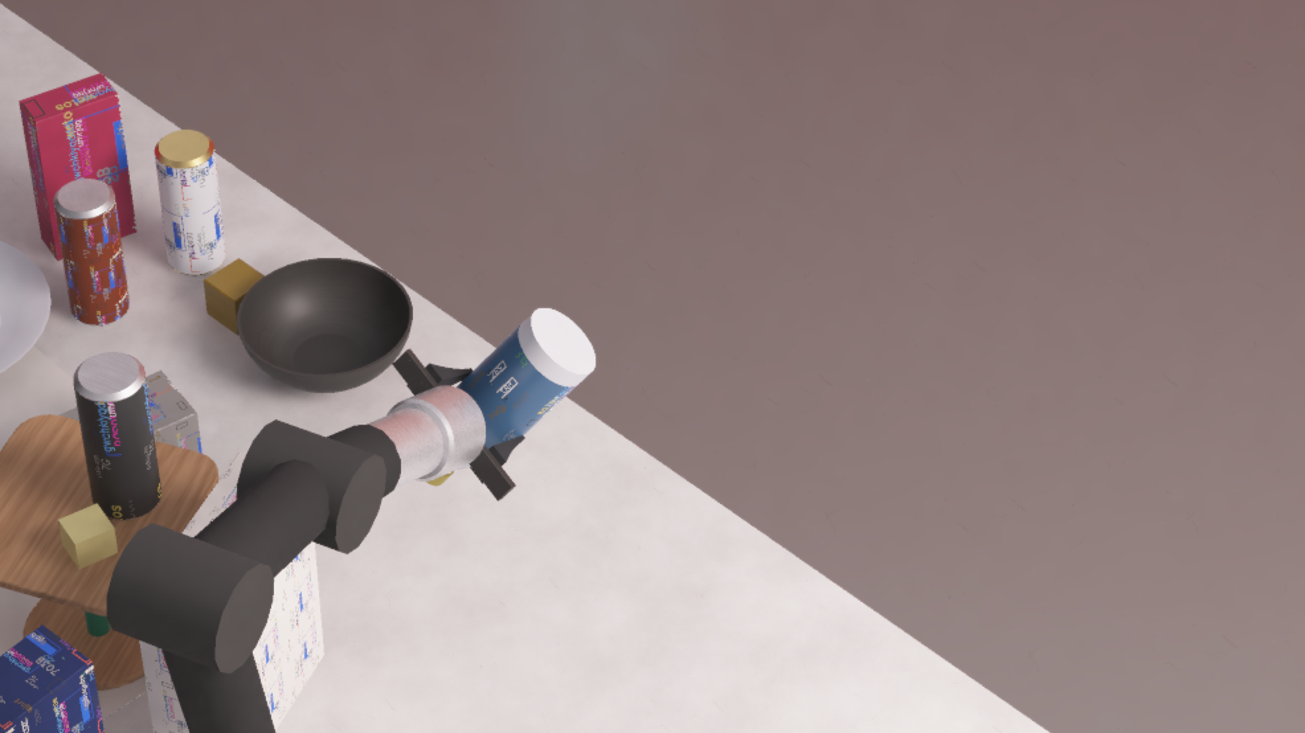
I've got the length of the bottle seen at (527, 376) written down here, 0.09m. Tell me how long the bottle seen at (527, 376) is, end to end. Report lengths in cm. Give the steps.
Real size = 9.0 cm (your figure)
There's nothing to calculate: the length is 9.0 cm.
